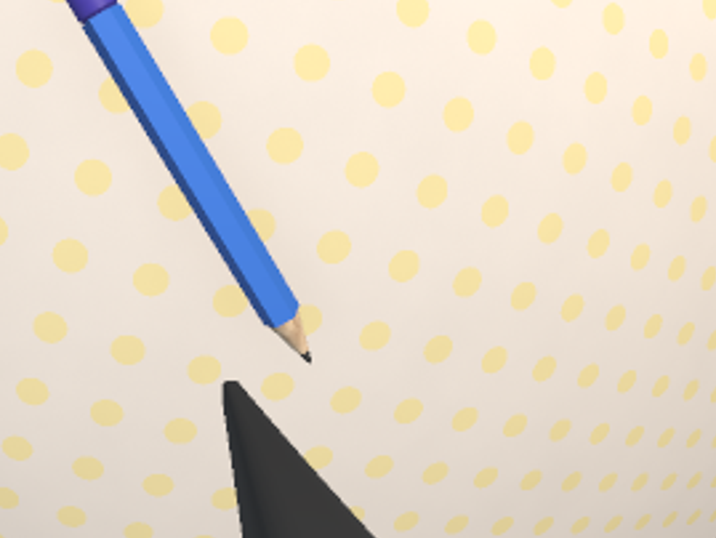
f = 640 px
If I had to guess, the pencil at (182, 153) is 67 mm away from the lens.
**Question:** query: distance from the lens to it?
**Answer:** Roughly 143 mm.

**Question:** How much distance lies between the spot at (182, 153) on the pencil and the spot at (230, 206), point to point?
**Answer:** Roughly 18 mm.

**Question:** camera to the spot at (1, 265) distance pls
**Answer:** Roughly 148 mm.

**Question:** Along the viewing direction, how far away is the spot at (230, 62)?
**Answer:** Roughly 149 mm.

